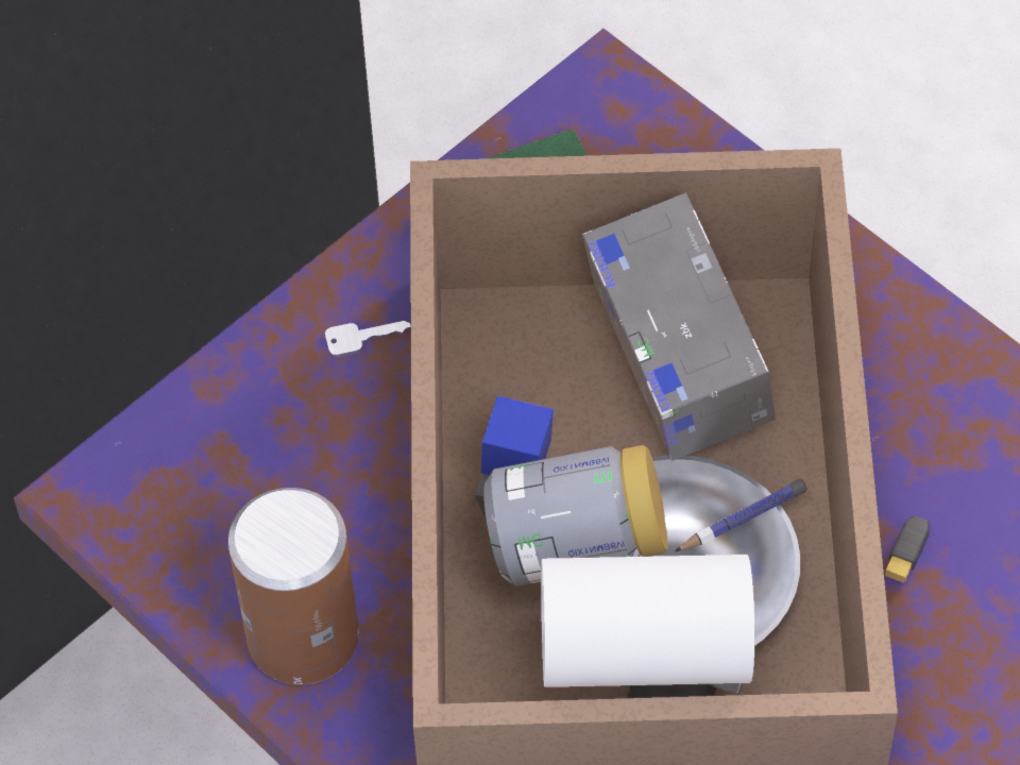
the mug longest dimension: 0.11 meters.
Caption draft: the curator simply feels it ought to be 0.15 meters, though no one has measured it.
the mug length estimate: 0.11 meters.
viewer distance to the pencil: 1.82 meters.
